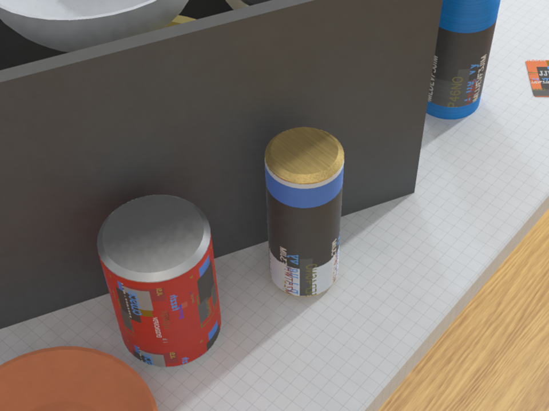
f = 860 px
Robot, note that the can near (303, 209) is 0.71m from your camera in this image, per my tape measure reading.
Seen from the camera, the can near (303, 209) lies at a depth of 0.71m.
